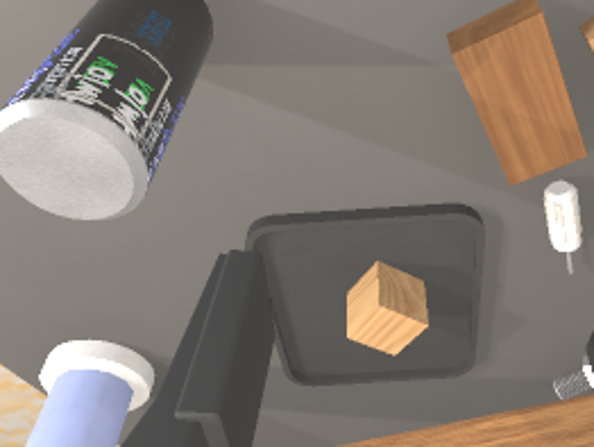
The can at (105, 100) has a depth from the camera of 21 centimeters.
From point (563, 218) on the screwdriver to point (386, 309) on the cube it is 13.4 centimeters.
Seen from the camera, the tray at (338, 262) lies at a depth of 42.3 centimeters.
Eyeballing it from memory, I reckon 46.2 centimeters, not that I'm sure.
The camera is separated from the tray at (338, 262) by 42.3 centimeters.
